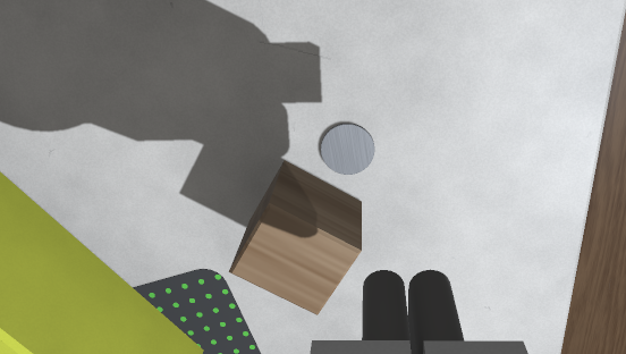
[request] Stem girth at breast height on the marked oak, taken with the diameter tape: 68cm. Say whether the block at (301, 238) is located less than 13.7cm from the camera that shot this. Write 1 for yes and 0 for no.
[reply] 0
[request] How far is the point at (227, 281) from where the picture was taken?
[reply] The point at (227, 281) has a depth from the camera of 25.6cm.
